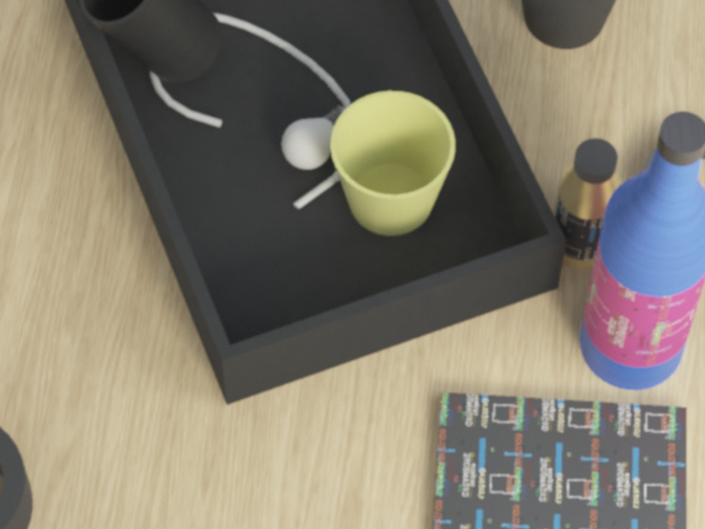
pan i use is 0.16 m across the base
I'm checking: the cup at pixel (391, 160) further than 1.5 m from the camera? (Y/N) Y
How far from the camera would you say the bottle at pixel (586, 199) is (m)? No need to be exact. 1.7 m
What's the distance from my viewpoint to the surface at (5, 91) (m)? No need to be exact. 1.8 m
